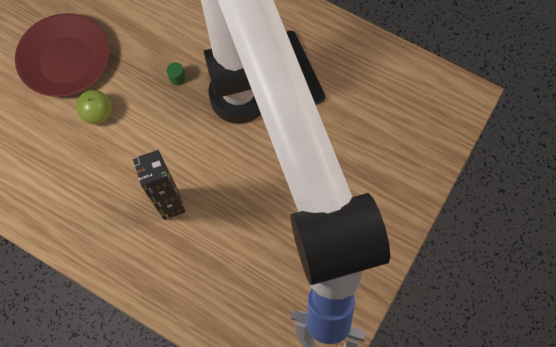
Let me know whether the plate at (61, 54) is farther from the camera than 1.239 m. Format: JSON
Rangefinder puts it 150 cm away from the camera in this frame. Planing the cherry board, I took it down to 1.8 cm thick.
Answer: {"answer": true}
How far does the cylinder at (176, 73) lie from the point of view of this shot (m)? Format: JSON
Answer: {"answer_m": 1.441}
